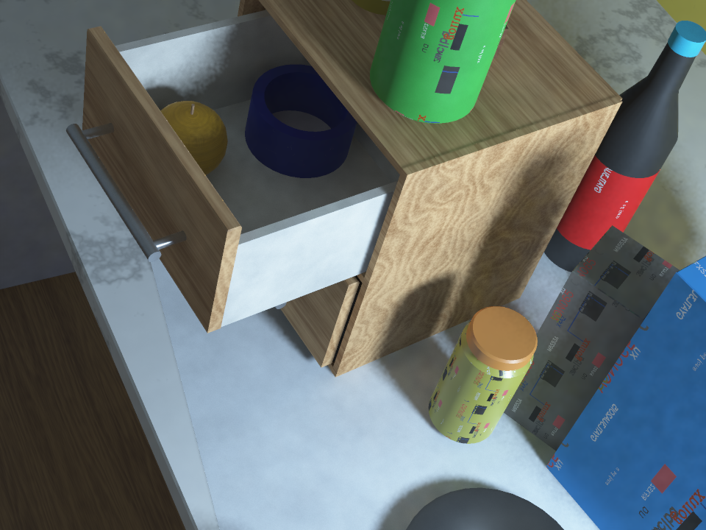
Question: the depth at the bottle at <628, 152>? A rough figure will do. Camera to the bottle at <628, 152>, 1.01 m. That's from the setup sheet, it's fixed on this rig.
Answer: 1.01 m

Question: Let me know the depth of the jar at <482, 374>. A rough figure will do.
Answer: Approximately 0.9 m

